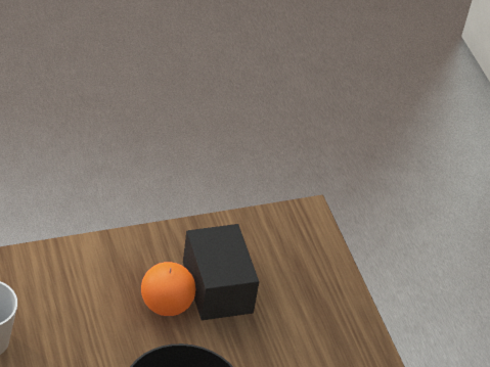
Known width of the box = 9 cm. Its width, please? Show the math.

Real size: about 9.0 cm (your figure)
So the width is 9.0 cm.
